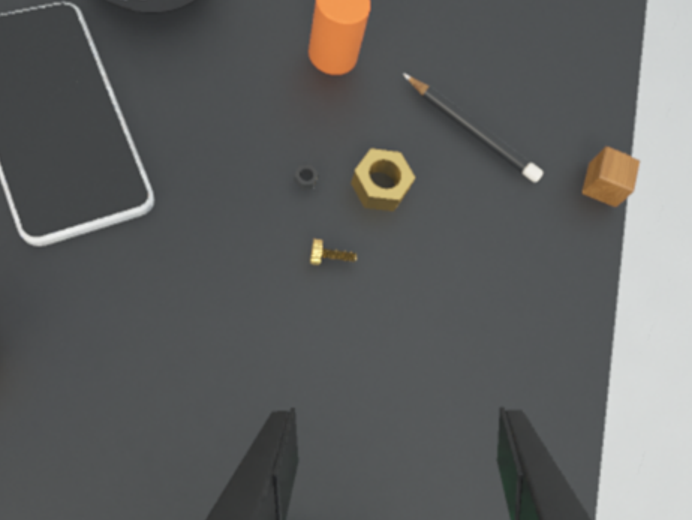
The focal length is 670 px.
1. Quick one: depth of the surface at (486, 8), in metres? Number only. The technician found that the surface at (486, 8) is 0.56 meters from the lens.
0.56
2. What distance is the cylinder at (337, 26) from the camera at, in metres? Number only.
0.463
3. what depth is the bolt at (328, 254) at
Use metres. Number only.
0.45
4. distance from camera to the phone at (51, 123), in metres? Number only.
0.455
